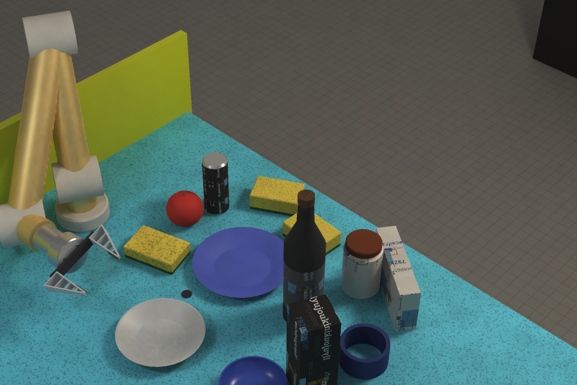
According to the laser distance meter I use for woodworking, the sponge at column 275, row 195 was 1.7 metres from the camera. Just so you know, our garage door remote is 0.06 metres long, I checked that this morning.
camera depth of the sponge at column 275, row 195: 1.7 metres
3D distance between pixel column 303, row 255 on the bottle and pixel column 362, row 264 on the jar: 0.13 metres
